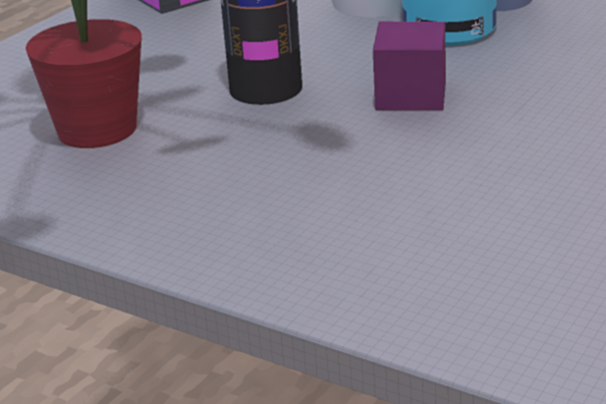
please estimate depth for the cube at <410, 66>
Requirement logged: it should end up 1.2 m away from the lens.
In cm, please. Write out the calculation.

Physical span ≈ 5.6 cm
Endpoints: (373, 66), (445, 66)
Apparent span = 445 − 373 = 72 px
Focal length ≈ 1250 px
Distance from the camera = focal length × physical span / apparent span = 1250 × 5.6 / 72 = 97.2 cm
